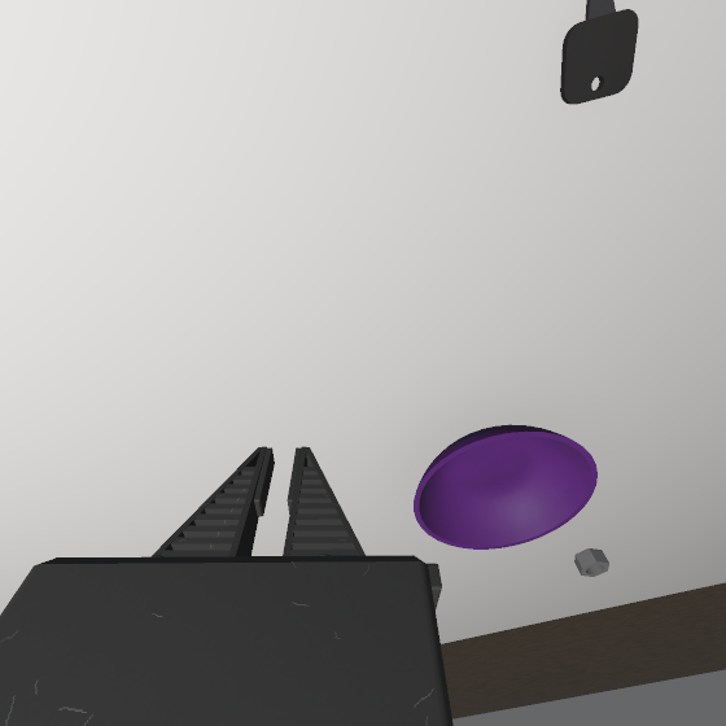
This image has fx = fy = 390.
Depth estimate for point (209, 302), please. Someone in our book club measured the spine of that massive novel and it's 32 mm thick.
Around 162 mm.
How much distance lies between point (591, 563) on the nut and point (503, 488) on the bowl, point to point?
It's about 112 mm.
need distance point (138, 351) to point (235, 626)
I get 144 mm.
